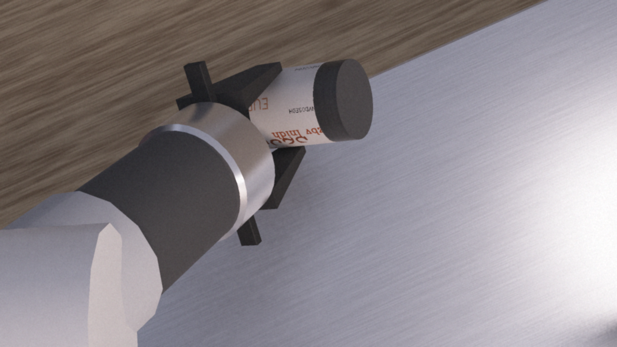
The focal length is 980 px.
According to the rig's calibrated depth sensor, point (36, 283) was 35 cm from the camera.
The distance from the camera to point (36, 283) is 35 cm.
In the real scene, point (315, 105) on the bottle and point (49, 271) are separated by 24.3 cm, point to point.
